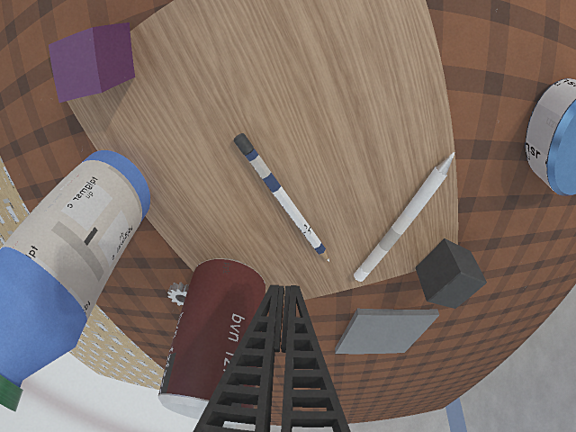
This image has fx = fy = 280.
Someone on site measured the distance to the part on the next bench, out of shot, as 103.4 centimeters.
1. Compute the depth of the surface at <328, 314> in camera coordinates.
Approx. 27.9 centimeters.
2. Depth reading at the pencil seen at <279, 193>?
Approx. 17.6 centimeters.
